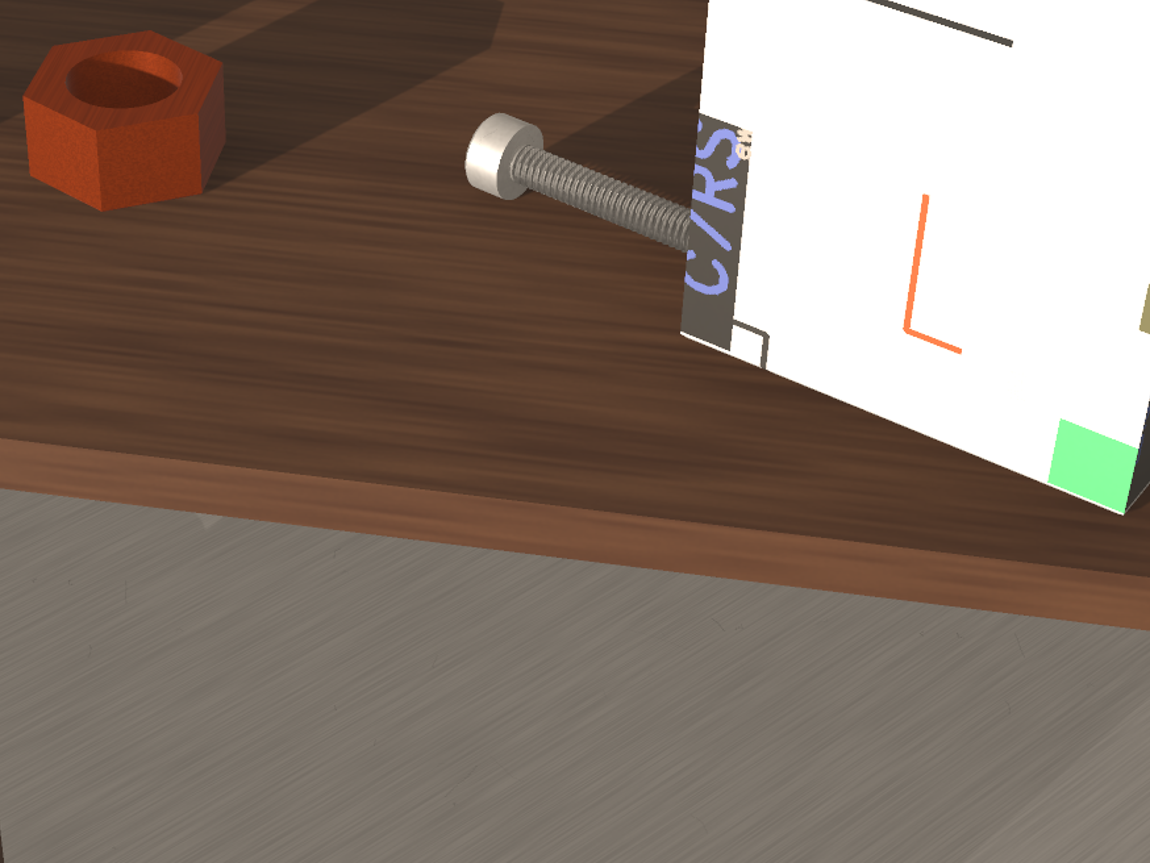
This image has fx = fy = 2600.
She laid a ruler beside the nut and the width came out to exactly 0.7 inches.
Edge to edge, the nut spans 0.7 inches.
